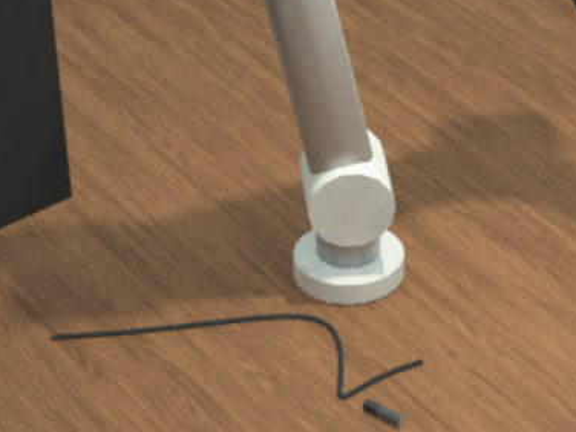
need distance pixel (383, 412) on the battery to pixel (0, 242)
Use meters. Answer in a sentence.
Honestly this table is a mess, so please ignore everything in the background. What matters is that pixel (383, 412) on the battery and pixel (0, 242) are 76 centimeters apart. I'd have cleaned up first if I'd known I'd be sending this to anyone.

Measured point to point, pixel (383, 412) on the battery and pixel (0, 242) are 0.76 m apart.

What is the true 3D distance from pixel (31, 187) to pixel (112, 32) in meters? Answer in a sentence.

The straight-line distance between pixel (31, 187) and pixel (112, 32) is 0.75 m.

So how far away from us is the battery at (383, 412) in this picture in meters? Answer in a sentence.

The range from the camera to the battery at (383, 412) is 3.22 m.

